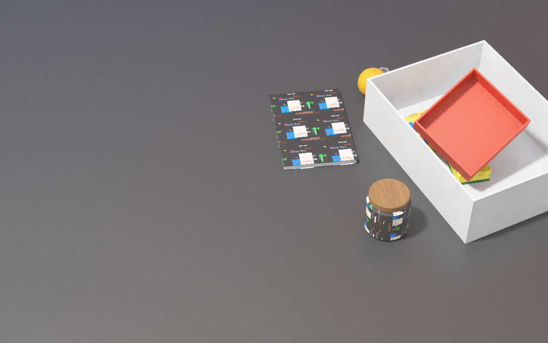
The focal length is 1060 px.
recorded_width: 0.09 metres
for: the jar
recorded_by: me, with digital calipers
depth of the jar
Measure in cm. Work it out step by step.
Real span ≈ 9.0 cm (your figure)
Endpoints: (365, 206), (409, 212)
Apparent span = √((409 − 365)² + (212 − 206)²) = 44 px
Distance = focal length × real span ÷ apparent span = 1060 × 9.0 ÷ 44 = 216.8 cm
